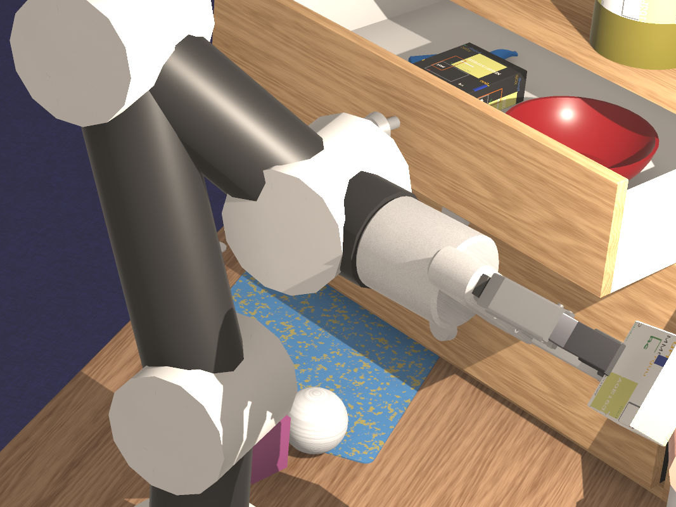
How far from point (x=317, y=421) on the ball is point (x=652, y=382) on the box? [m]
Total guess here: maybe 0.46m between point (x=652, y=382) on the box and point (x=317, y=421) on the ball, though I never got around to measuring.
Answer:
About 0.49m.
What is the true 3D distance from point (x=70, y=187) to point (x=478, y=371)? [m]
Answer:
About 1.68m.
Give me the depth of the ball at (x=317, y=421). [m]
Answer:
About 1.88m.
